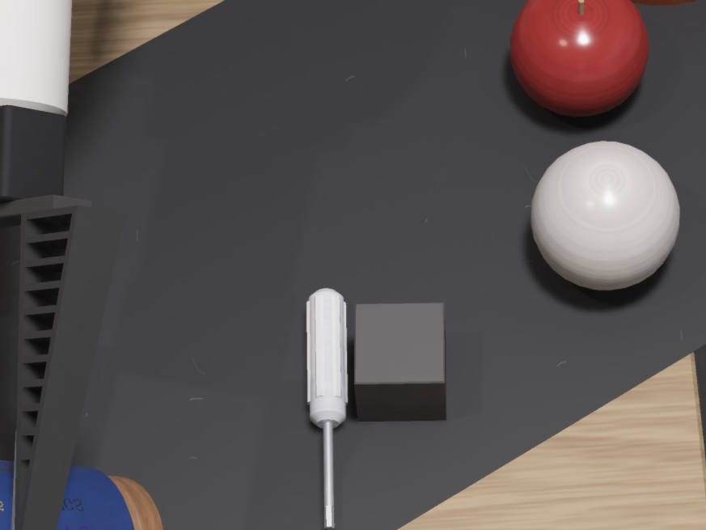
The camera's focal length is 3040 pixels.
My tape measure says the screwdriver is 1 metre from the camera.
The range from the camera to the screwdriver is 1 metre.
